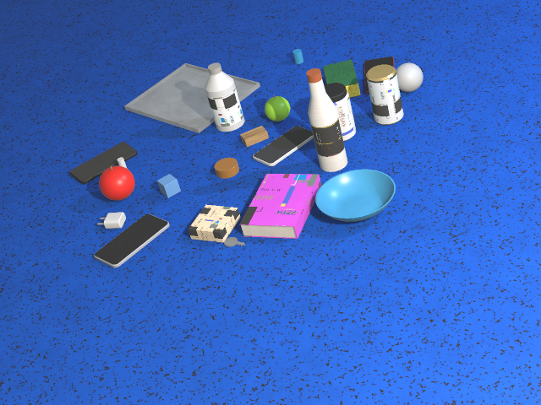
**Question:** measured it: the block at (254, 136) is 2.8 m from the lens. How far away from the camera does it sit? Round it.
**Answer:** 2.8 m

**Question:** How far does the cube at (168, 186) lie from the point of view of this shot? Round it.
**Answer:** 2.7 m

